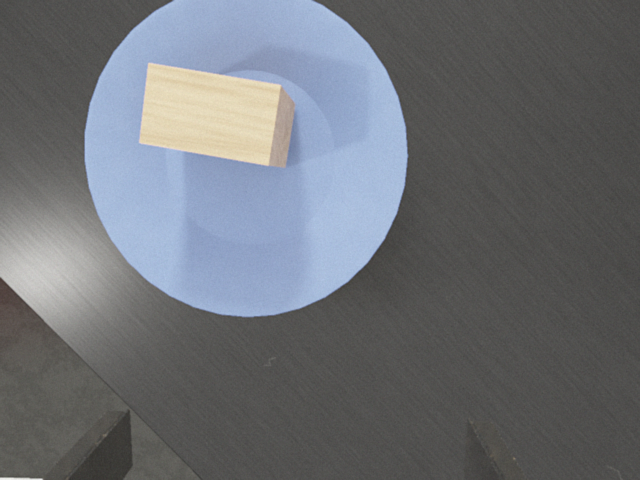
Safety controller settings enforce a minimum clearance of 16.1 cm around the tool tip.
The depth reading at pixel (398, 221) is 24.7 cm.
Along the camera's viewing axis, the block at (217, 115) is 19.2 cm out.
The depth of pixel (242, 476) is 27.3 cm.
